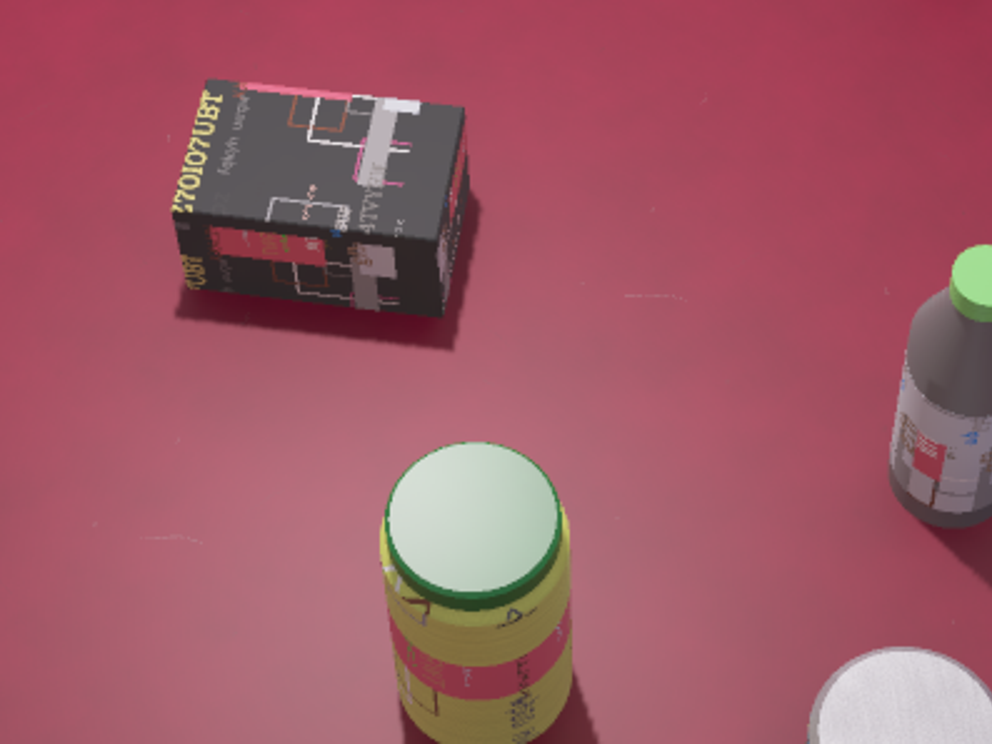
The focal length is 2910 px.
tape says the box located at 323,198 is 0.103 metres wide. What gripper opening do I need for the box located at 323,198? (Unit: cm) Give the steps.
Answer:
Physical size = 10.3 cm (as stated)
There's nothing to calculate: the width is 10.3 cm.
